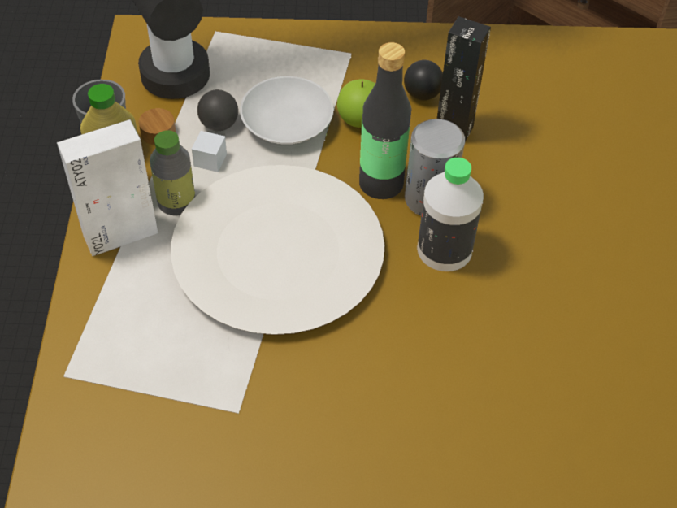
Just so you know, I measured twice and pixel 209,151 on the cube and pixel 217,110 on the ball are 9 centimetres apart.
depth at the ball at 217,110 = 194 centimetres
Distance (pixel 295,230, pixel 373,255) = 15 centimetres
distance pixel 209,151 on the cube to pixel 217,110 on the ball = 9 centimetres
